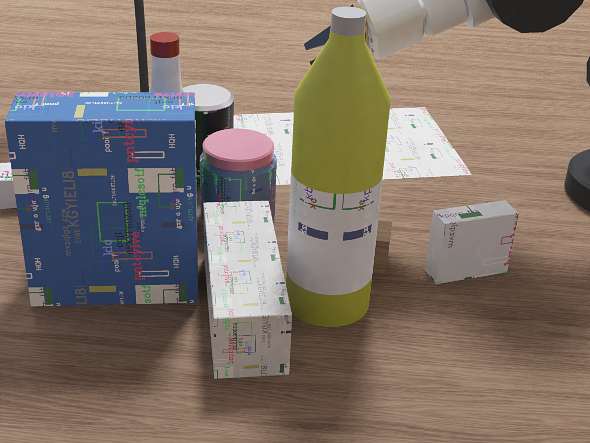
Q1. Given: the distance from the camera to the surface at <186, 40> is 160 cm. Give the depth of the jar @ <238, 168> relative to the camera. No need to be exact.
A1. 102 cm

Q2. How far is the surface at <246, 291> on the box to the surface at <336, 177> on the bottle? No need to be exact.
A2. 14 cm

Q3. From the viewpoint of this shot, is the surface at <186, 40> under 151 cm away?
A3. no

